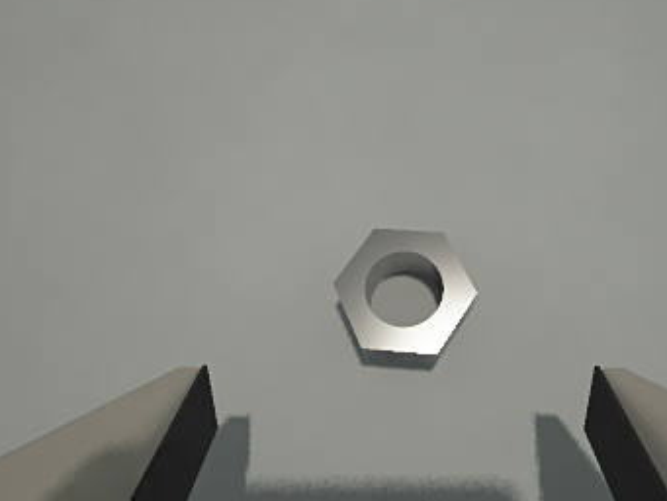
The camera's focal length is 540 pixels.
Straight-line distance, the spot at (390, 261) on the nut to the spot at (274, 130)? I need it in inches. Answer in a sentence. Between the spot at (390, 261) on the nut and the spot at (274, 130), the distance is 2.6 in.
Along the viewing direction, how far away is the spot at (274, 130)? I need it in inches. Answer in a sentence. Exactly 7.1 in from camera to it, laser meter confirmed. The camera sees the spot at (274, 130) at a depth of 7.1 in.
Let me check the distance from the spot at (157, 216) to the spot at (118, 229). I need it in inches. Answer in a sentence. The direct distance between the spot at (157, 216) and the spot at (118, 229) works out to 0.5 in.
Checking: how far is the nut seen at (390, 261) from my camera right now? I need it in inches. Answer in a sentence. The nut seen at (390, 261) is at a depth of 5.7 in.
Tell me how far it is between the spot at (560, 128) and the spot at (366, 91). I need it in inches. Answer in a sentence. The straight-line distance between the spot at (560, 128) and the spot at (366, 91) is 2.5 in.
